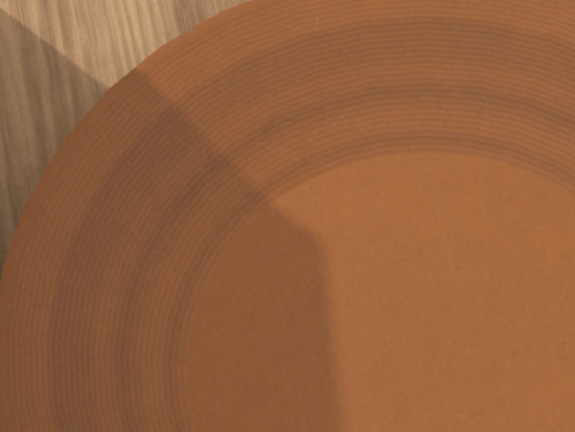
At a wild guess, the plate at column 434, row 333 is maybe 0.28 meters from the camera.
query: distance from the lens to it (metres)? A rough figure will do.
0.65 meters
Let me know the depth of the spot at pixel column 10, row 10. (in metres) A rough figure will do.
0.7 meters
